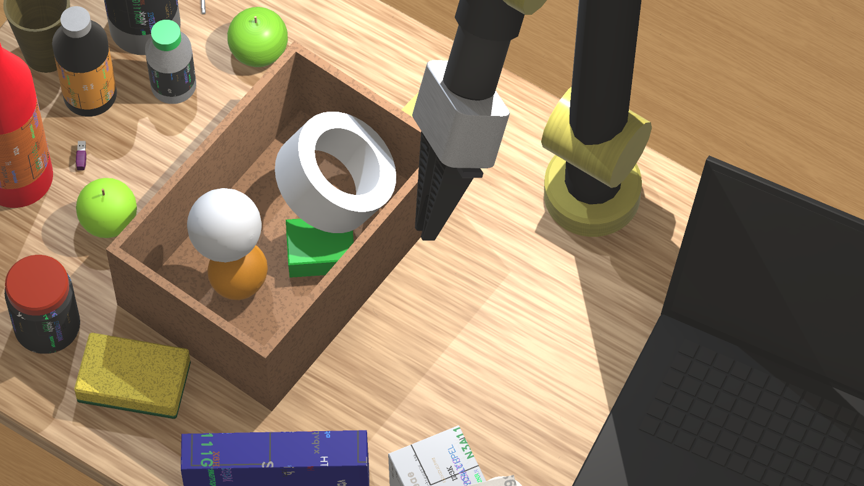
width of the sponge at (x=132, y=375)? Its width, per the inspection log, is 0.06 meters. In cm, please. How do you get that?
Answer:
Real span ~ 6.0 cm (your figure)
So the width is 6.0 cm.
